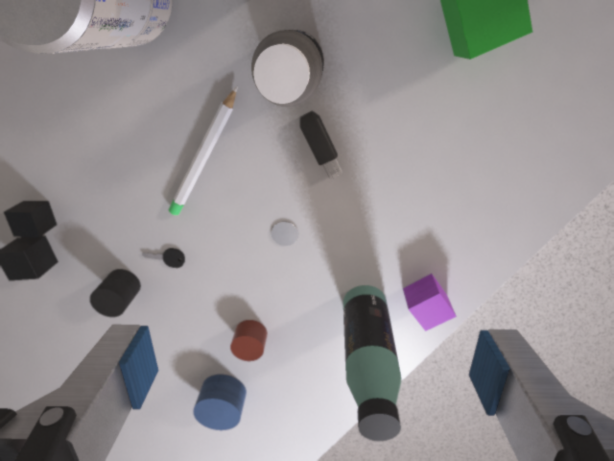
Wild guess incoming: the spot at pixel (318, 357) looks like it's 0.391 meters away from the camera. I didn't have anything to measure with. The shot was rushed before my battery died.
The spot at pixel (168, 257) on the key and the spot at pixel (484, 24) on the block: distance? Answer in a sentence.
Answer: I get 0.325 meters.
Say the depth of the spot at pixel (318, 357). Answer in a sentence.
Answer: The depth is 0.434 meters.
